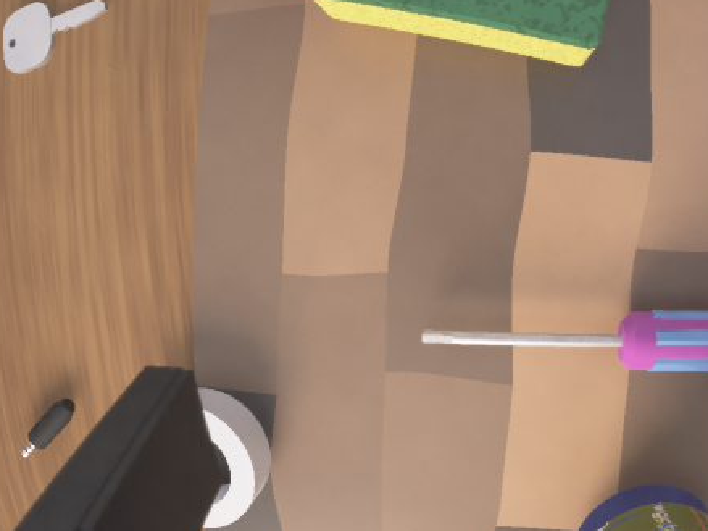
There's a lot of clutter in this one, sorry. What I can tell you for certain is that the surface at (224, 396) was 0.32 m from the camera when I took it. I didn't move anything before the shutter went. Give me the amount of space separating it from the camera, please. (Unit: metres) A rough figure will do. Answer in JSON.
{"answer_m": 0.32}
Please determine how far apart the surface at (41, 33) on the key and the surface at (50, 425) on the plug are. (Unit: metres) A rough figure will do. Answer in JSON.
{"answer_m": 0.21}
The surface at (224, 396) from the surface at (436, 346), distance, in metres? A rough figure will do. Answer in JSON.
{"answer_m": 0.11}
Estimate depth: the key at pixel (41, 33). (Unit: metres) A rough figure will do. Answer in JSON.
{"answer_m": 0.32}
